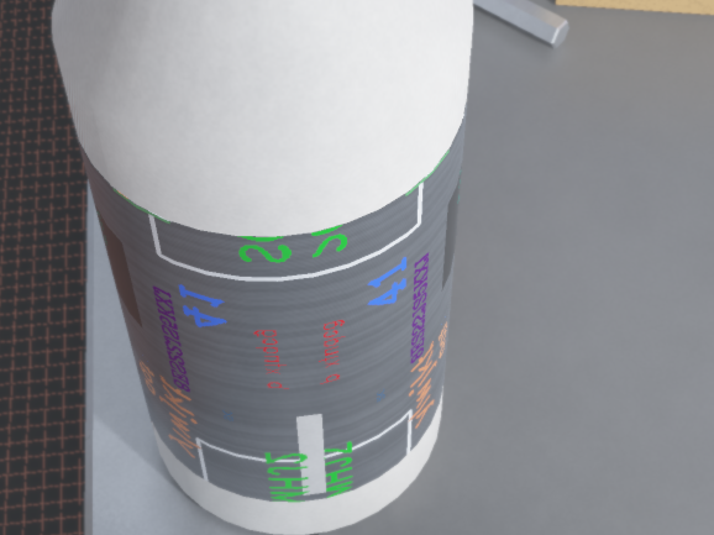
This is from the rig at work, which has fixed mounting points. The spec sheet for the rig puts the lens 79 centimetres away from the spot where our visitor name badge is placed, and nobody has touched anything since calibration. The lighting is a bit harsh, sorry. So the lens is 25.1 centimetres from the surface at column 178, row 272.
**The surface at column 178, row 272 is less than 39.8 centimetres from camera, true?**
Yep.

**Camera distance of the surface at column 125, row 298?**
28.1 centimetres.

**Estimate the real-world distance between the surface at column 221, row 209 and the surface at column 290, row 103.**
2.5 centimetres.

